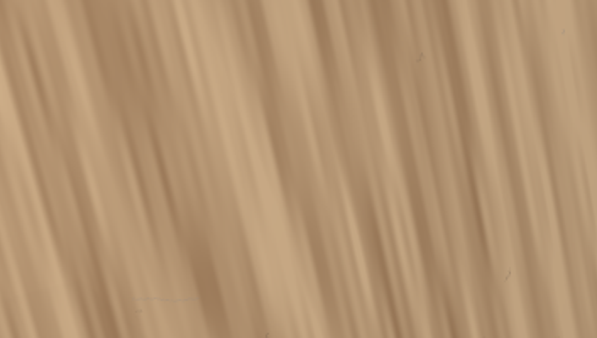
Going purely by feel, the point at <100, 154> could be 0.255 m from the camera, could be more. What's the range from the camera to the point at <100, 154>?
0.243 m.
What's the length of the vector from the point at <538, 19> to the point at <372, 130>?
0.052 m.
